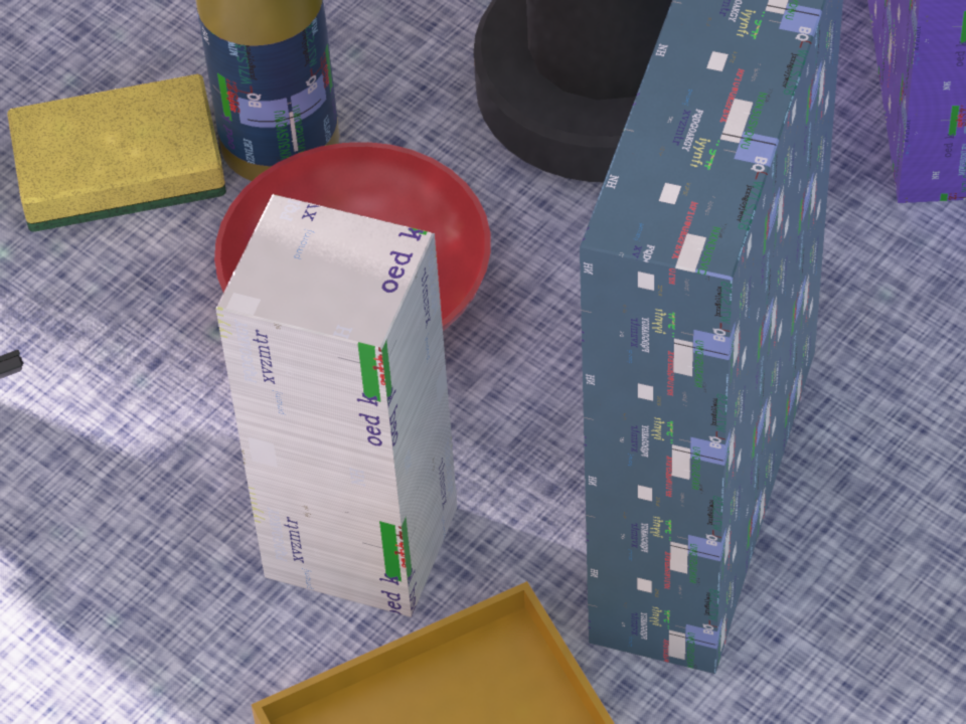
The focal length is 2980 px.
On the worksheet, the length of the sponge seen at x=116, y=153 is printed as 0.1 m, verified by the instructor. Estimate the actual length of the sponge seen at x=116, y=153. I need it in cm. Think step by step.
Real size = 10.0 cm (given)
Answer: 10.0 cm
